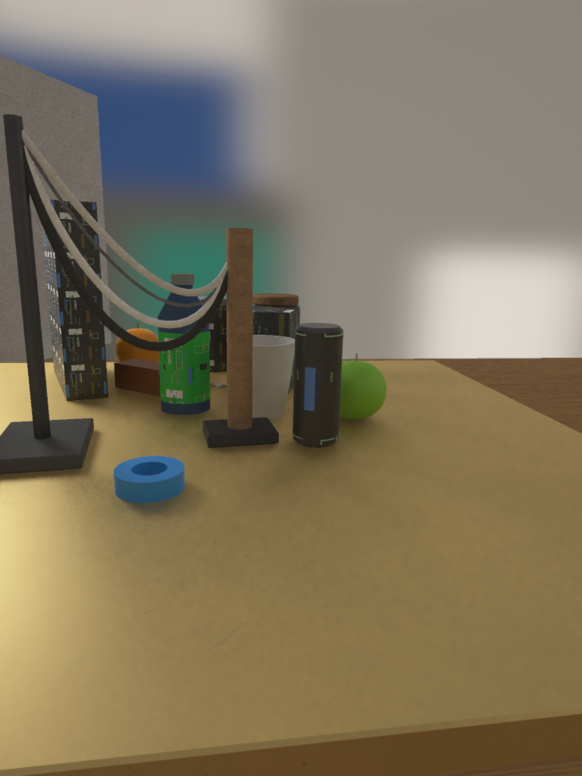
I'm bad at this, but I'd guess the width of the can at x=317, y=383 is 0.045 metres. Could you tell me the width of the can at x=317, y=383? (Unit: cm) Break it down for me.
Distance from the camera: about 59.8 cm
Edge pixels: (294, 384), (340, 385)
Size in pixels = sqrt((340 - 294)^2 + (385 - 384)^2) = 46 px
Focal length: about 540 px
True size = distance from the camera * size in pixels / focal length = 59.8 * 46 / 540 = 5.1 cm
